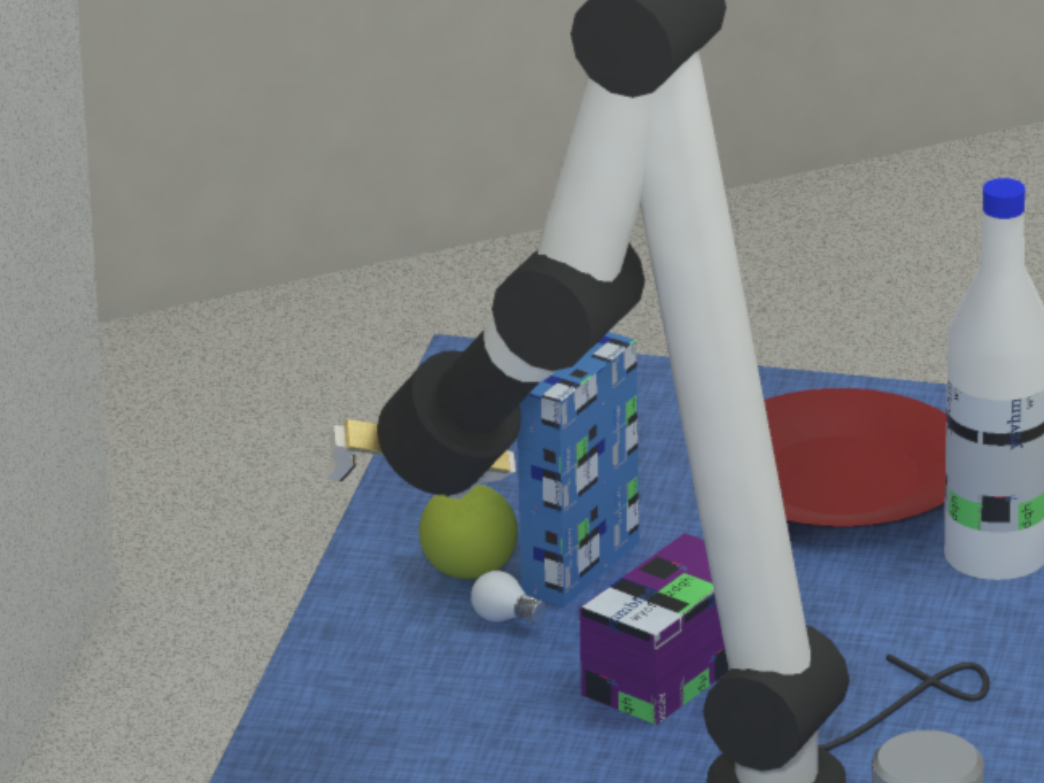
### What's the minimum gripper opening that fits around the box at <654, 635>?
0.12 metres

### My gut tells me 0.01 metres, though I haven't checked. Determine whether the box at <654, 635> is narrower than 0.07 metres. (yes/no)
no

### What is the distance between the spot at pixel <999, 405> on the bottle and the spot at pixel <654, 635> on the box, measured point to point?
0.32 metres

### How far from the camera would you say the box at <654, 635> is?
4.42 metres

